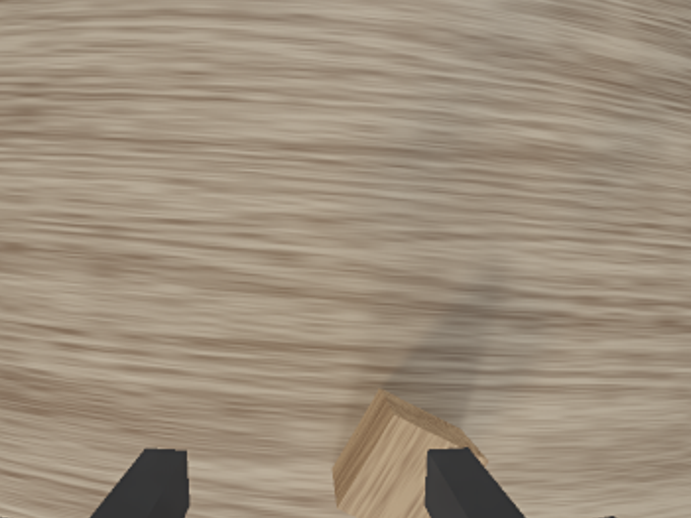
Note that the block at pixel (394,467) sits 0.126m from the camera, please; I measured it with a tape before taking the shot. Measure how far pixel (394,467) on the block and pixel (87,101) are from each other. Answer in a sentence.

A straight line from pixel (394,467) on the block to pixel (87,101) would be 0.122m long.

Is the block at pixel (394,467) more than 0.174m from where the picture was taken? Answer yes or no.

No

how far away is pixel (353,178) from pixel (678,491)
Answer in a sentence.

The direct distance between pixel (678,491) and pixel (353,178) works out to 0.142m.

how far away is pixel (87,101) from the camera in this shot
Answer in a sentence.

Pixel (87,101) has a depth from the camera of 0.145m.

